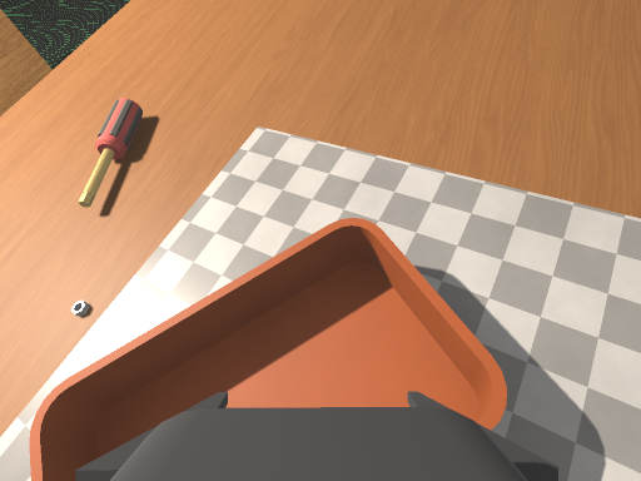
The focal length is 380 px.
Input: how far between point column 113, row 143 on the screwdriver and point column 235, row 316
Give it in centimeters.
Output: 23.4
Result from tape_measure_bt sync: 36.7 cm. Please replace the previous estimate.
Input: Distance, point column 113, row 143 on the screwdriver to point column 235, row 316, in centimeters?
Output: 36.7
